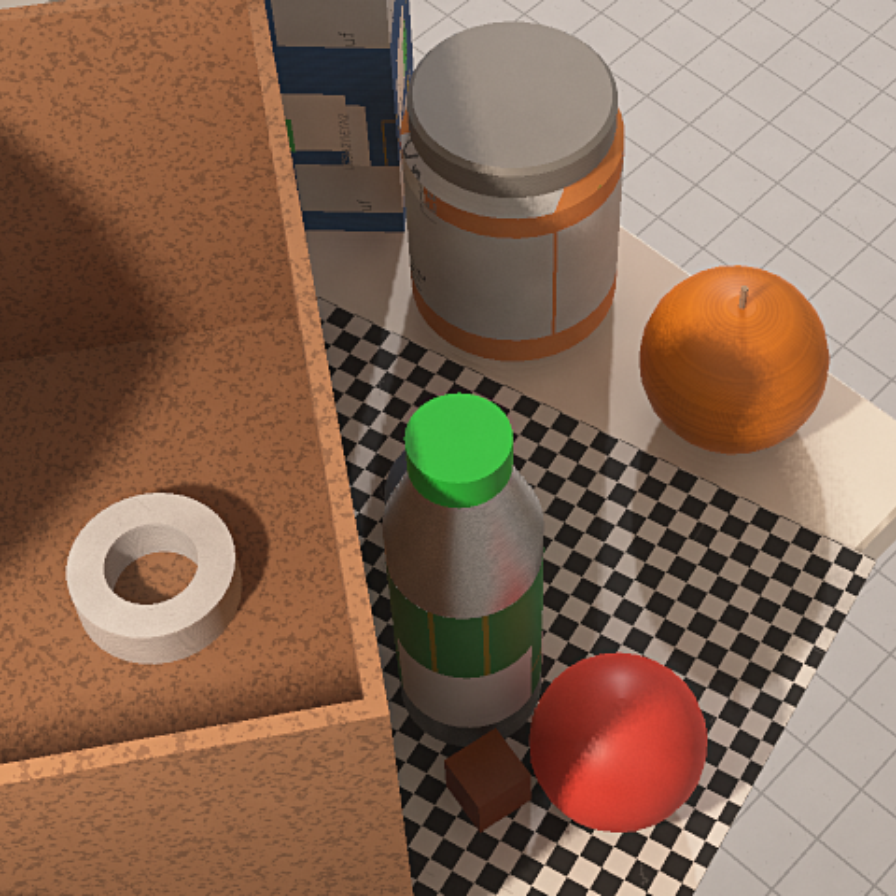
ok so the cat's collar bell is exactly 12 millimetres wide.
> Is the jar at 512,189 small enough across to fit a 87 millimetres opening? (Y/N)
Y.
